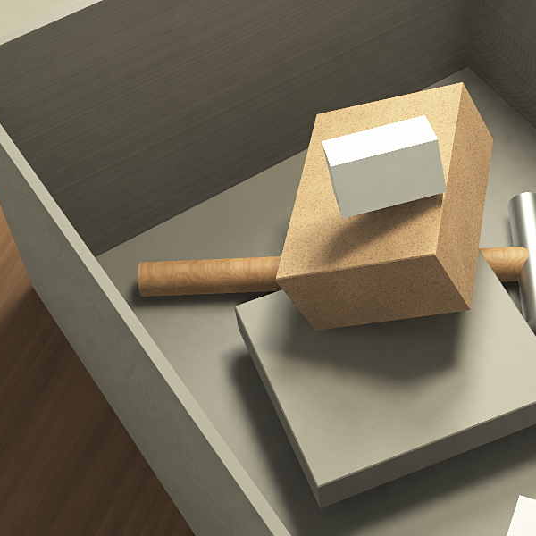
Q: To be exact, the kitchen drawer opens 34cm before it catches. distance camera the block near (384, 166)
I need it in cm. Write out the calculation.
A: Actual size ~ 6.6 cm
Opposite edges: (330, 180), (439, 152)
Size in the image = sqrt((439 - 330)**2 + (180 - 152)**2) = 113 px
Focal length ~ 1240 px
Distance = focal length * actual size / size in the image = 1240 * 6.6 / 113 = 72.4 cm
